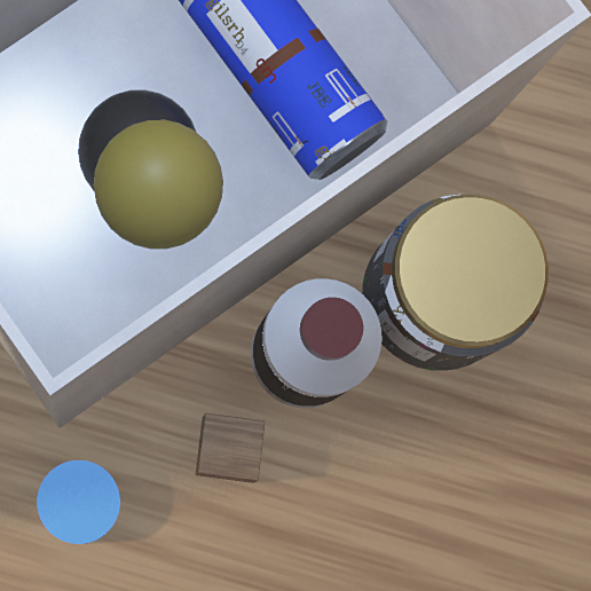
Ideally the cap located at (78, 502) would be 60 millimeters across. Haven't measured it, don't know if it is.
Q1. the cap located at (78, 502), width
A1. 44 millimeters

